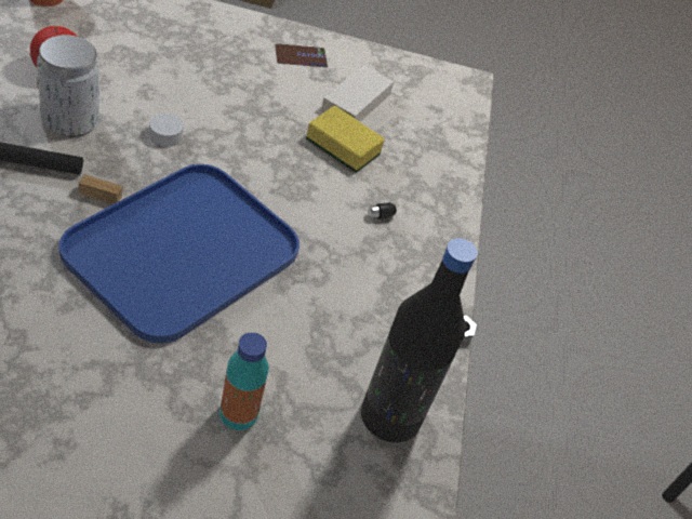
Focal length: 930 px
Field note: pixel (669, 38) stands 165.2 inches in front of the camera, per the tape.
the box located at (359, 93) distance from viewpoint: 74.9 inches
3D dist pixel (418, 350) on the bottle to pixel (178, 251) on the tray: 20.6 inches
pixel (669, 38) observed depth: 165.2 inches
